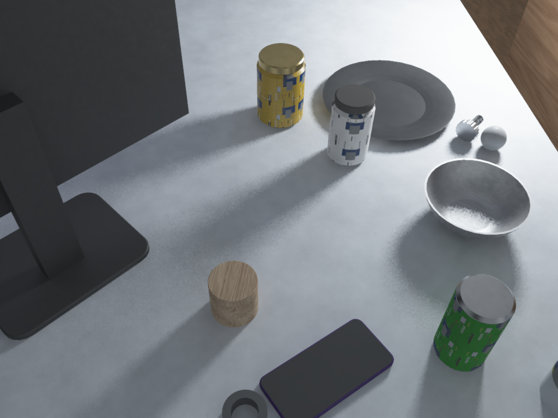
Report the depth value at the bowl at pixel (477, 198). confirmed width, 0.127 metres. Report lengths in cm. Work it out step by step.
Physical span = 12.7 cm, as given
Edges: (426, 198), (531, 198)
Span in pixels = 531 - 426 = 105 px
Focal length ~ 560 px
Depth = focal length * physical span / span in pixels = 560 * 12.7 / 105 = 67.7 cm
